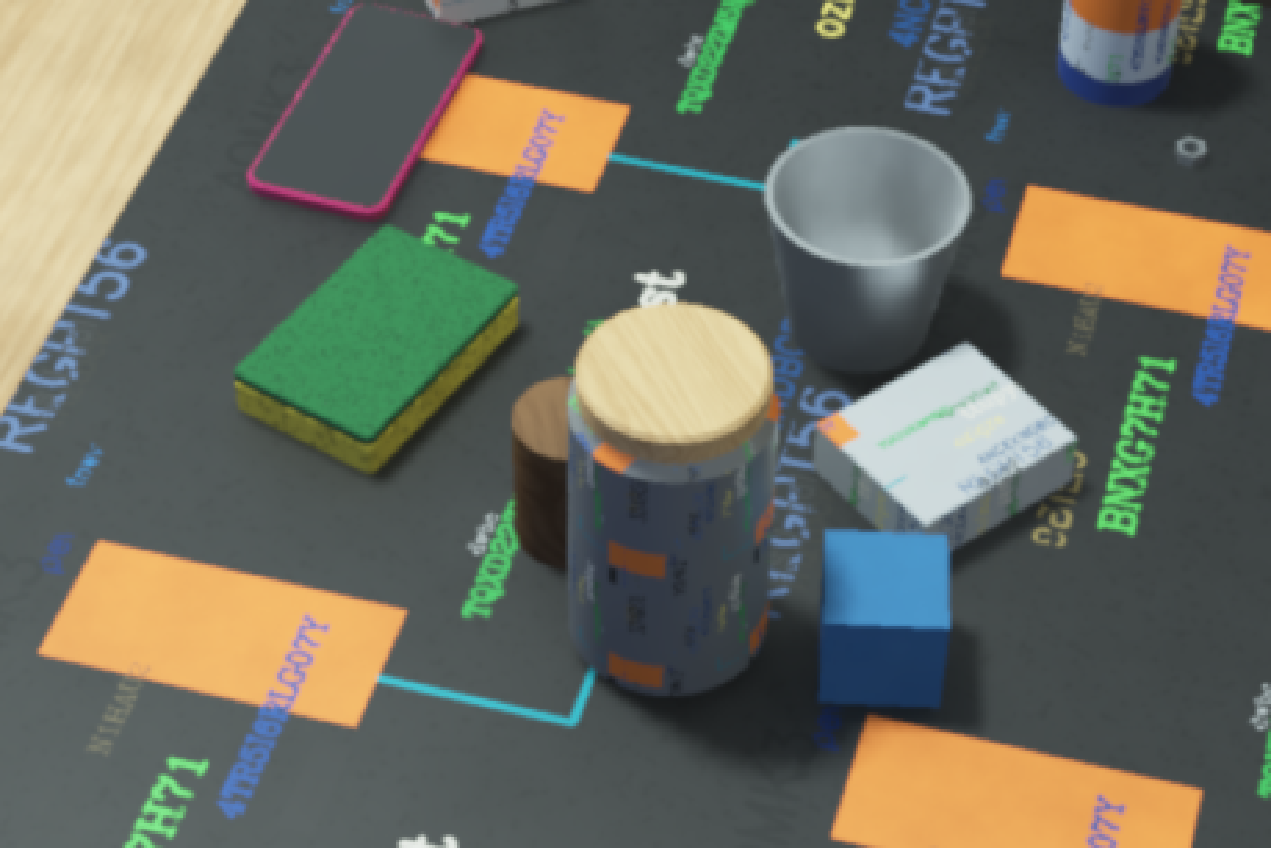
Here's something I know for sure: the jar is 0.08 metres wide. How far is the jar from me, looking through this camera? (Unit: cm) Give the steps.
Real span = 8.0 cm, as given
Endpoints: (569, 498), (773, 498)
Apparent span = 773 − 569 = 204 px
Focal length ≈ 3300 px
Distance from the camera = focal length × real span / apparent span = 3300 × 8.0 / 204 = 129.4 cm
